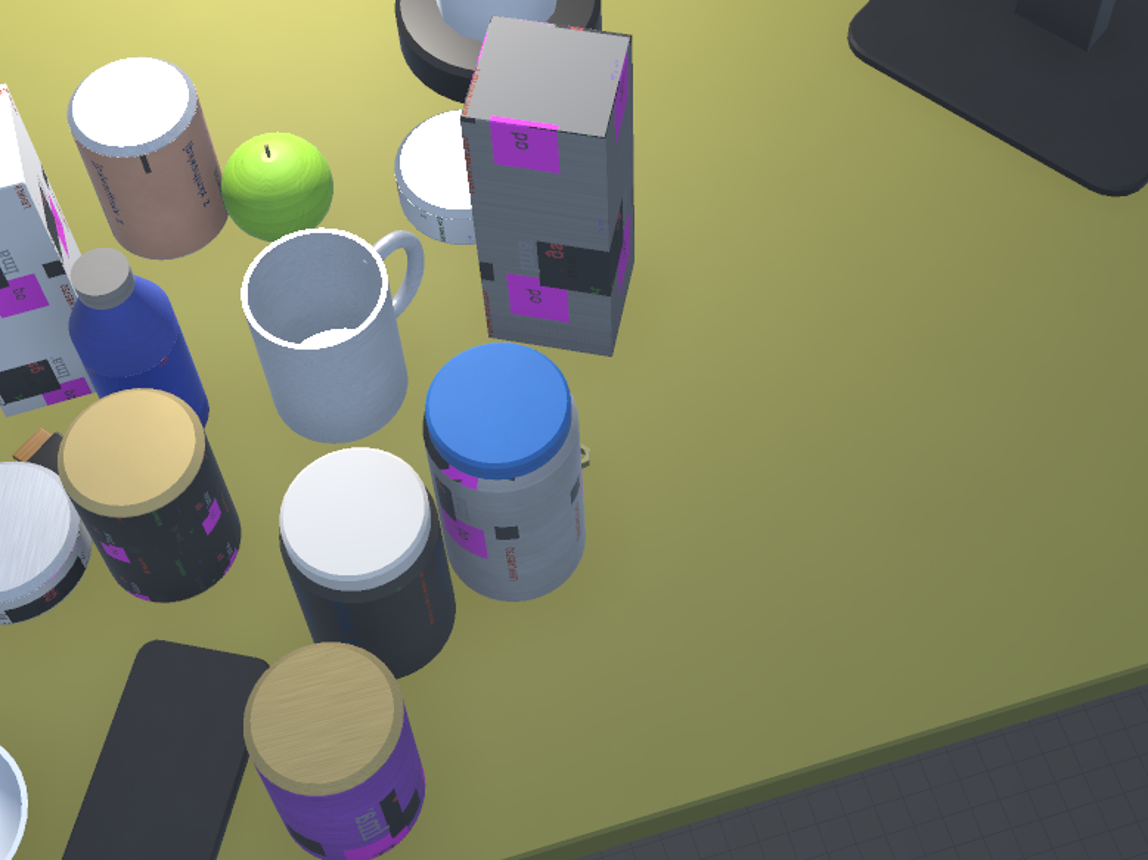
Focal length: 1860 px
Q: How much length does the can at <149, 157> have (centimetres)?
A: Approximately 12.3cm
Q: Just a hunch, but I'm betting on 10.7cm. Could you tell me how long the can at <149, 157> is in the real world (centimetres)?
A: Approximately 12.3cm
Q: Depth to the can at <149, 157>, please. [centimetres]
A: Approximately 105cm
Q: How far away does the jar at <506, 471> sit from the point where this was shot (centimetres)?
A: Approximately 88.3cm
